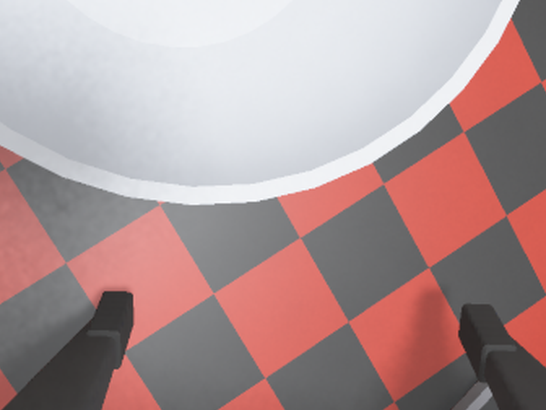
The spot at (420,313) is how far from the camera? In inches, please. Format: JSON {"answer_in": 7.4}
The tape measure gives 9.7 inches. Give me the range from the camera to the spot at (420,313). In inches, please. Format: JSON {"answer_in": 9.7}
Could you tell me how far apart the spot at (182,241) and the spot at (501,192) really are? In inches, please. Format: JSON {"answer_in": 3.9}
